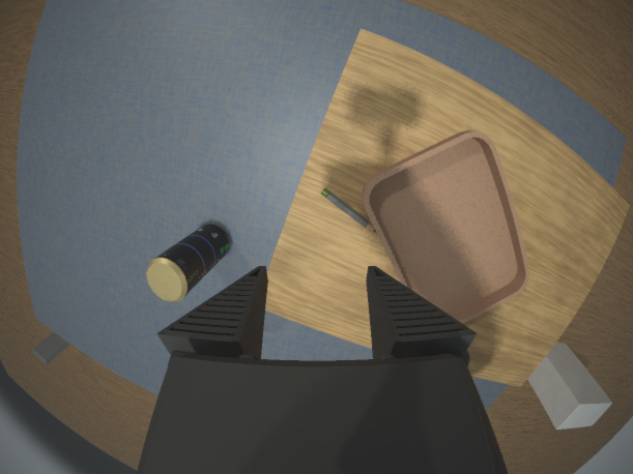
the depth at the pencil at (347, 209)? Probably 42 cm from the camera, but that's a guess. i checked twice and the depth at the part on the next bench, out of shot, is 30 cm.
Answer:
~36.3 cm
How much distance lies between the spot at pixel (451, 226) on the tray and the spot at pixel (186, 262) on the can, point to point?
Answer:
~32.5 cm
